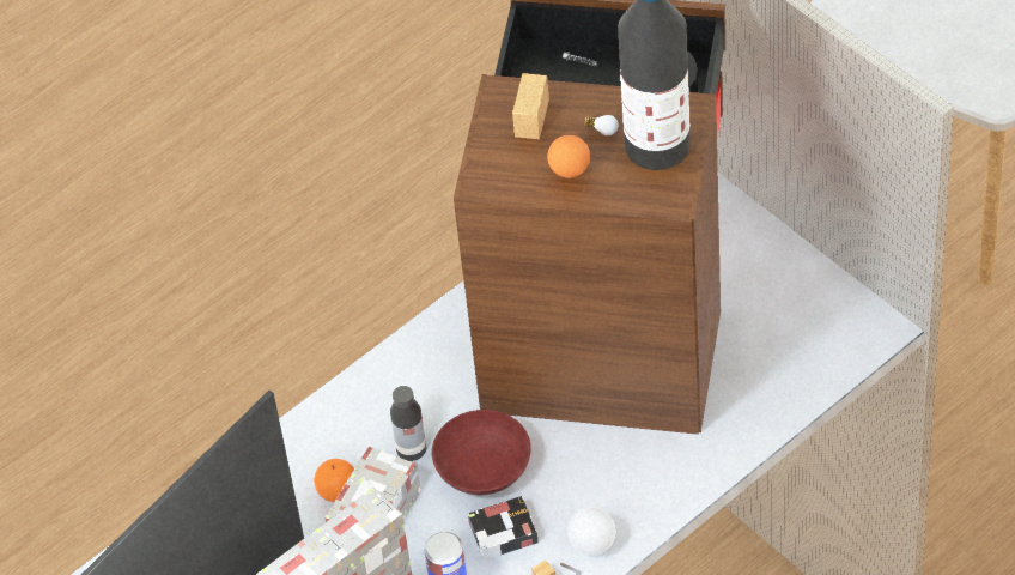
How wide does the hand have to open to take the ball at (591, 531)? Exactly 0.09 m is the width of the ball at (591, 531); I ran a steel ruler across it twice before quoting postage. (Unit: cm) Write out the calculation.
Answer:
True span = 9.0 cm (from the question)
So the width is 9.0 cm.
